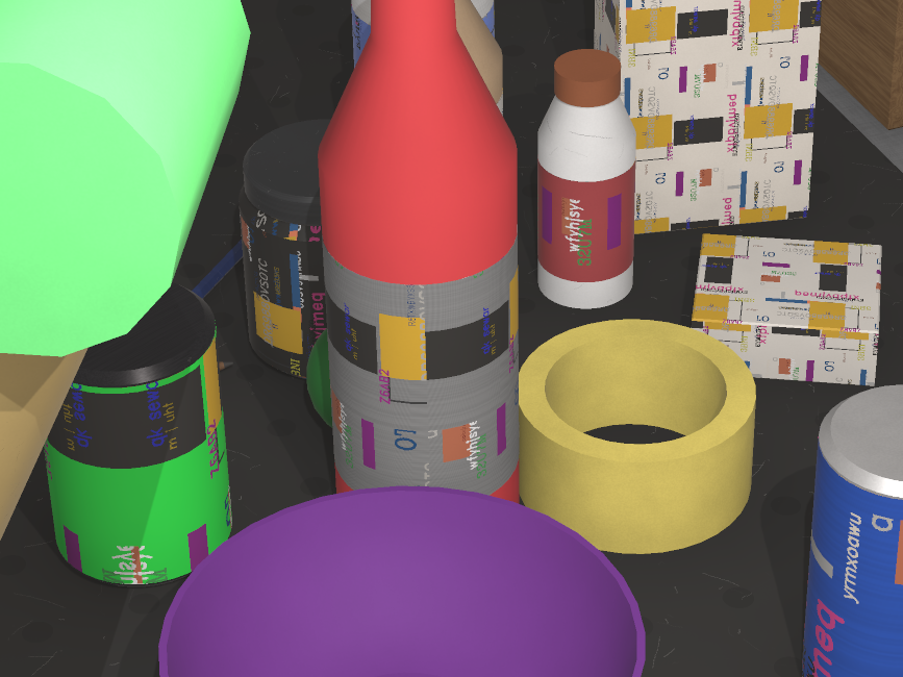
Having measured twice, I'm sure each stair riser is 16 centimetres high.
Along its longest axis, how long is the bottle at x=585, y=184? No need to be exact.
12 centimetres

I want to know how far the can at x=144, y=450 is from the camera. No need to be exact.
106 centimetres

